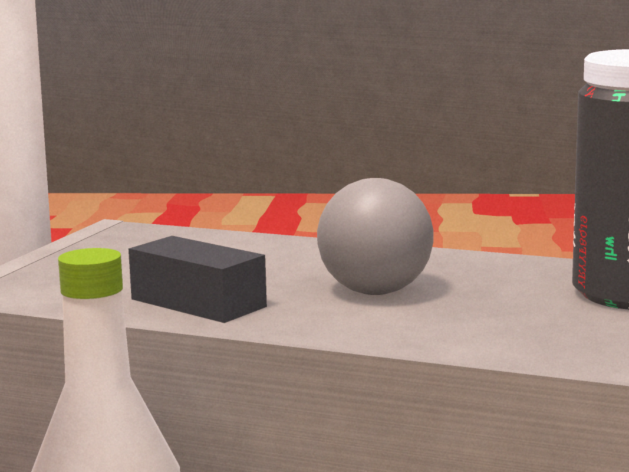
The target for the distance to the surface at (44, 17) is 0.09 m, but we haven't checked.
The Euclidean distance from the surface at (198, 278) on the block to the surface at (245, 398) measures 0.07 m.
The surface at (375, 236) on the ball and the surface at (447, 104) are 3.41 m apart.
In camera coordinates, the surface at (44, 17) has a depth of 5.04 m.
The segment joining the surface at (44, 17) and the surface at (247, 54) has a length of 1.03 m.
